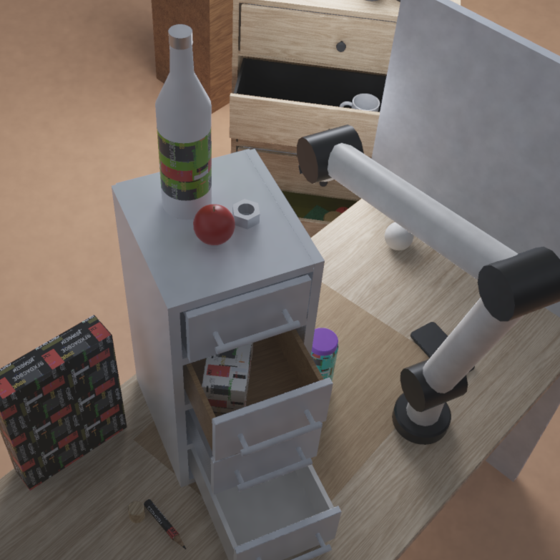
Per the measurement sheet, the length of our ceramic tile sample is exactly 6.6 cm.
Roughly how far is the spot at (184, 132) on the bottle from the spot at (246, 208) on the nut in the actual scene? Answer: 18.3 cm
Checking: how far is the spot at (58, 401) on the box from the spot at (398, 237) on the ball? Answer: 87.6 cm
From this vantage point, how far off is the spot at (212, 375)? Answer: 133.2 cm
